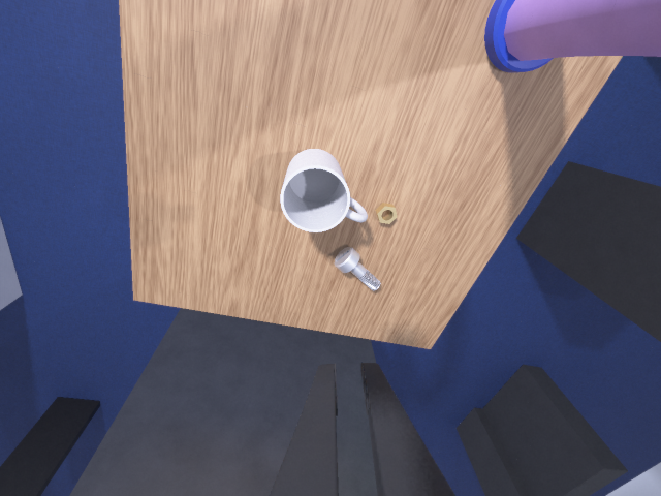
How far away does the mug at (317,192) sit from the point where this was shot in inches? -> 15.1 inches
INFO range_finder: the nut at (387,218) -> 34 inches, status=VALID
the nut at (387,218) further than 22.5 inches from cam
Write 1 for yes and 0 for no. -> 1
